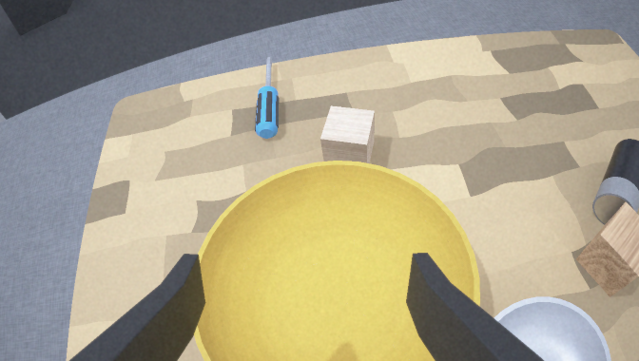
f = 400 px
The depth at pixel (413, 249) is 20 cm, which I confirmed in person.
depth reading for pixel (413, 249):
20 cm
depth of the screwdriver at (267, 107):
26.4 cm
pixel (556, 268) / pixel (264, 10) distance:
145.6 cm
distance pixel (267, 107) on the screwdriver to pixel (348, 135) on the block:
6.8 cm
